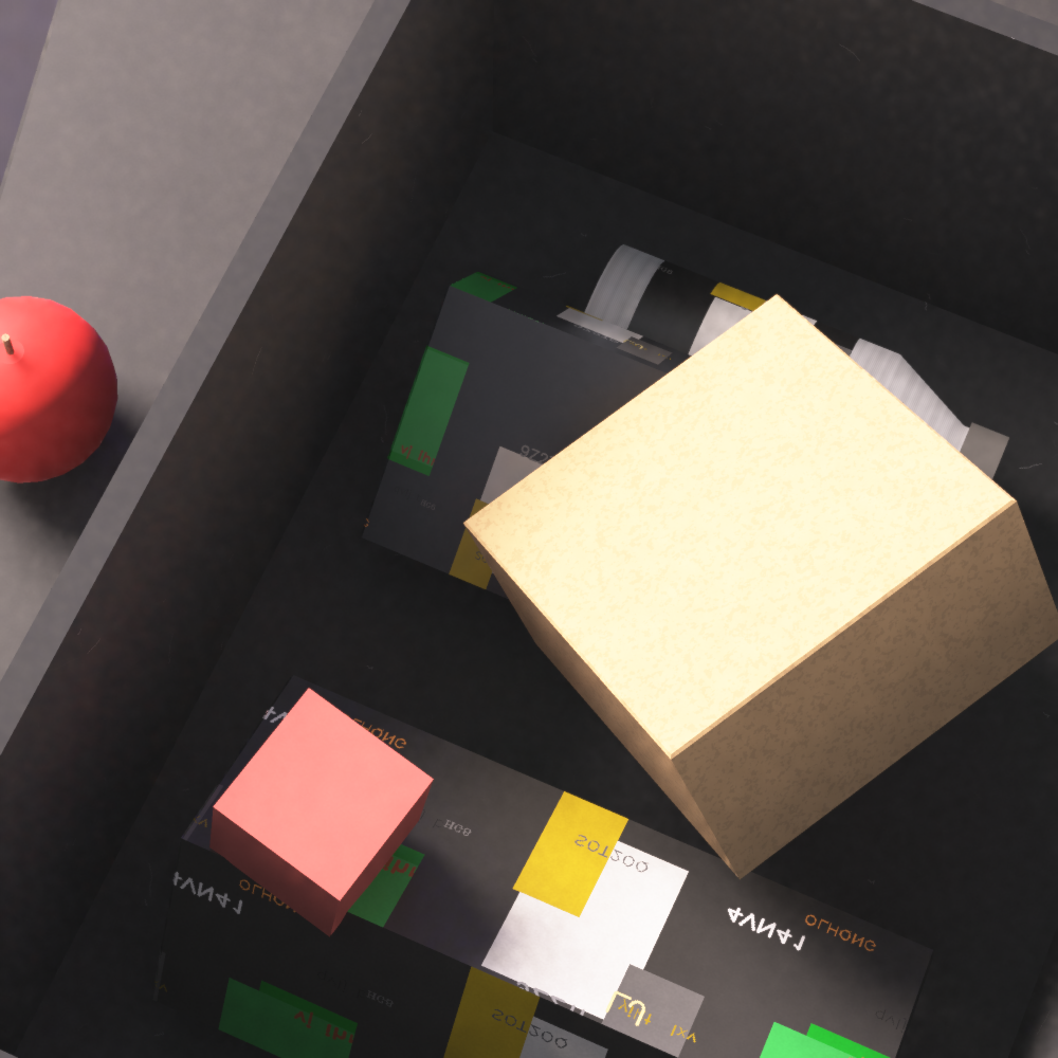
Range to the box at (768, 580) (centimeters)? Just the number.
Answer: 74.8
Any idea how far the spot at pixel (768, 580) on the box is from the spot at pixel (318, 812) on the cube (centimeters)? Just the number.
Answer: 13.6
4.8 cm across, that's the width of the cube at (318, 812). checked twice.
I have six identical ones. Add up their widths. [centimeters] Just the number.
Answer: 28.8
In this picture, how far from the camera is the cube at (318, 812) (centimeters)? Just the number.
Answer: 73.3
